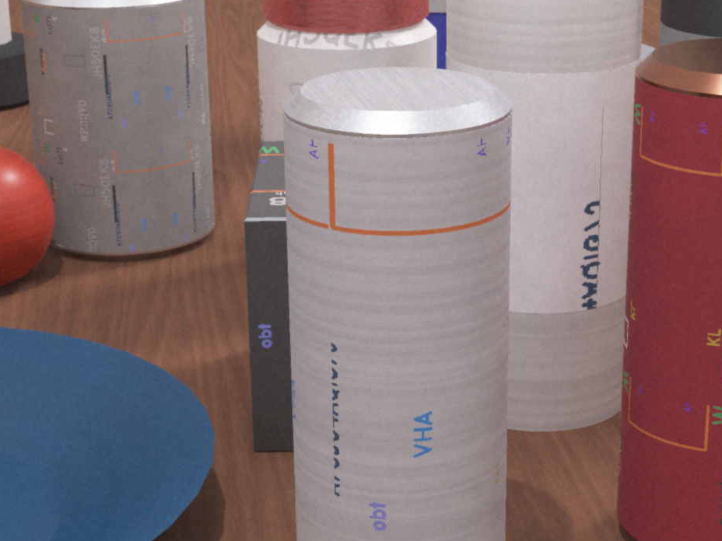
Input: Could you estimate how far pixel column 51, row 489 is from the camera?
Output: Around 47cm
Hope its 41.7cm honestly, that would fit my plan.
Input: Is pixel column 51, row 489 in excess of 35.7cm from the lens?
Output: Yes
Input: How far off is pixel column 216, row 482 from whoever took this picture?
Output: Around 48.1cm
